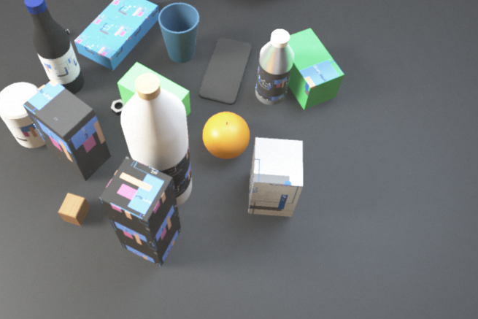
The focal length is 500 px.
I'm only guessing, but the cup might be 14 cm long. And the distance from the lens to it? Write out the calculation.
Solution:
Real span: about 11.7 cm
Endpoints: (178, 3), (178, 62)
Span in pixels = 62 - 3 = 59 px
Depth = focal length * real span / span in pixels = 500 * 11.7 / 59 = 99.2 cm
